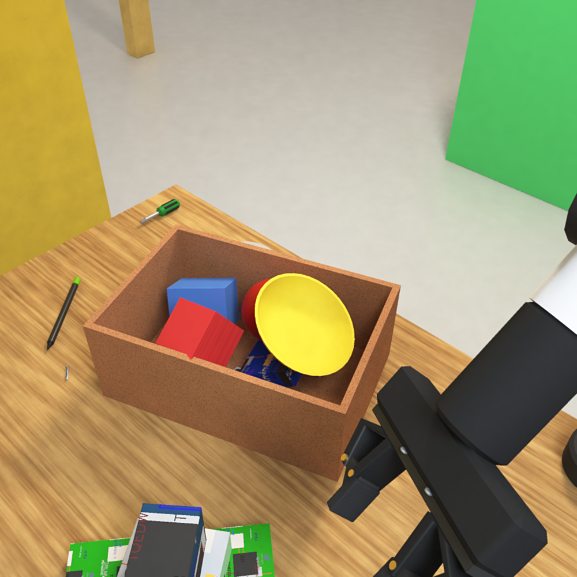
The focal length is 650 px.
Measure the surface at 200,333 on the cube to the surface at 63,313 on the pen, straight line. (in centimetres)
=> ~29.1 cm
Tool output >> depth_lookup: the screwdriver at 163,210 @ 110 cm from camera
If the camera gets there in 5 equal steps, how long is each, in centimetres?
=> 22 cm
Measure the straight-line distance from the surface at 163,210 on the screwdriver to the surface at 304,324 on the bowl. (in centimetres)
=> ~43.9 cm
